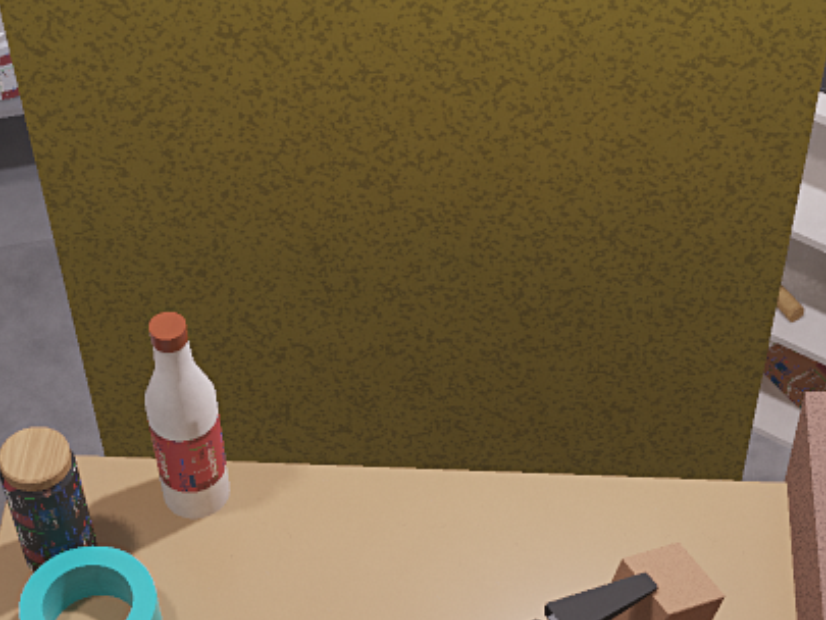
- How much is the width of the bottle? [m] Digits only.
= 0.06
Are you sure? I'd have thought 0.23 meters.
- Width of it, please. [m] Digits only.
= 0.06
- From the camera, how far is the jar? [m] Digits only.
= 1.6
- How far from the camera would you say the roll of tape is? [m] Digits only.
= 1.67
